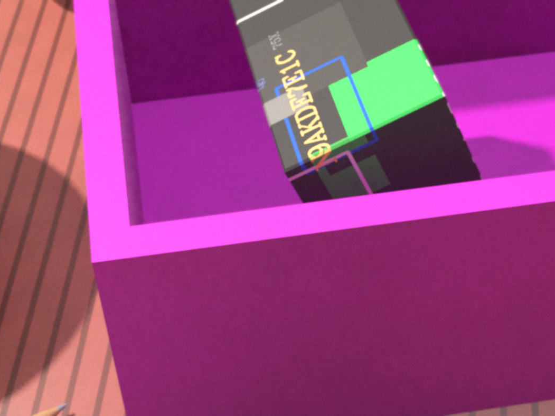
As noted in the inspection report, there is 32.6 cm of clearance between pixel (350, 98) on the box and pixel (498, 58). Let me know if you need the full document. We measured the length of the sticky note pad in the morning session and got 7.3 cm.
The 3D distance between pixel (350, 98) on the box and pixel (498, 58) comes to 32.6 cm.
